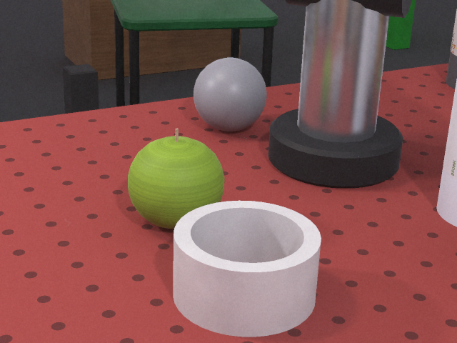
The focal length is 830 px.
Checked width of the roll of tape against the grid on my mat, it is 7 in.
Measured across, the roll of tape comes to 7 in.
